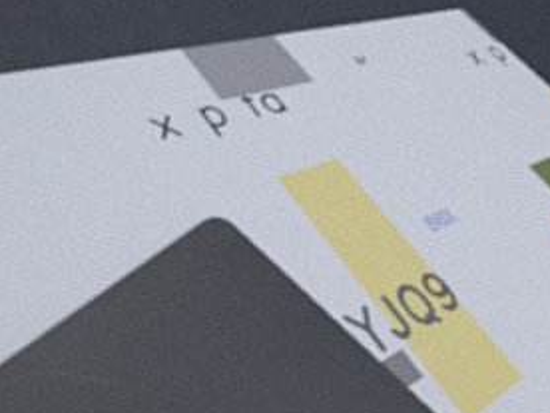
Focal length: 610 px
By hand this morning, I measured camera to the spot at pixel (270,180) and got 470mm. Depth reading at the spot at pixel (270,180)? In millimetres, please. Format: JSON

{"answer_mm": 470}

